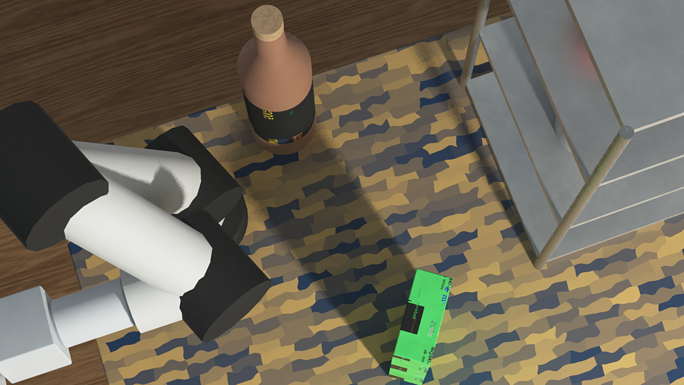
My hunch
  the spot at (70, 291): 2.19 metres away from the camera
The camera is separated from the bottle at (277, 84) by 1.26 metres.
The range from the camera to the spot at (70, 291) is 2.14 metres.
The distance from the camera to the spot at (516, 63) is 1.31 metres.
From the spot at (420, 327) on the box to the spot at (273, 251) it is 0.25 metres.
